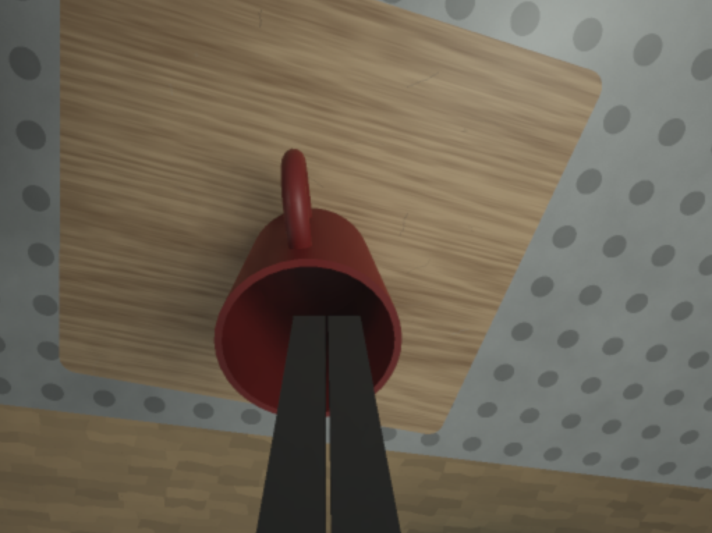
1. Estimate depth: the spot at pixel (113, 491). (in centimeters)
I'd say 139.6 centimeters.
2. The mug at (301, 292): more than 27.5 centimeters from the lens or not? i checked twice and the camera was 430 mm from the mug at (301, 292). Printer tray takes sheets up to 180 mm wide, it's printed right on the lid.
yes
